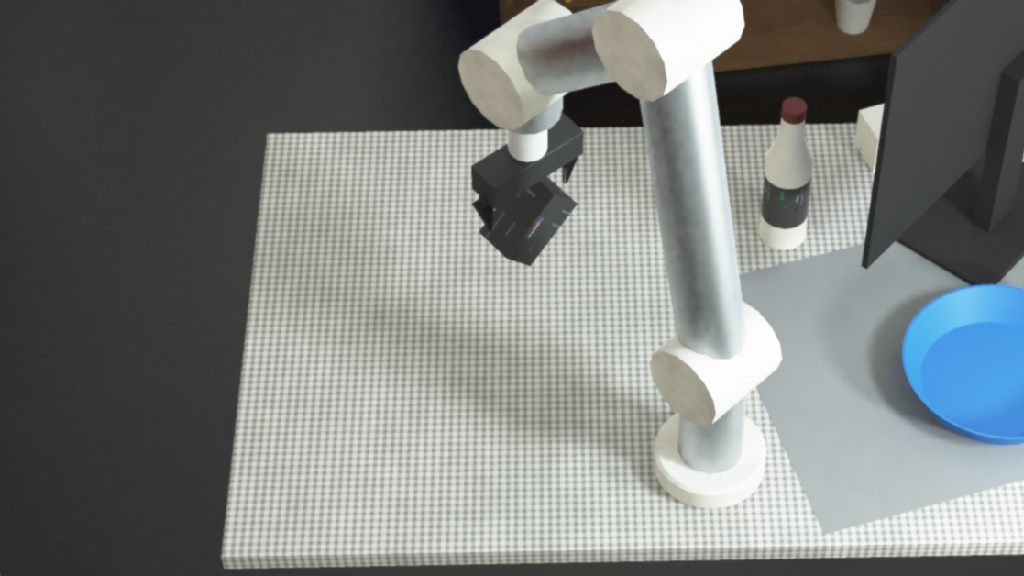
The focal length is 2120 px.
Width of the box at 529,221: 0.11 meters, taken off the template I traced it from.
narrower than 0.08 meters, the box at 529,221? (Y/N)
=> N
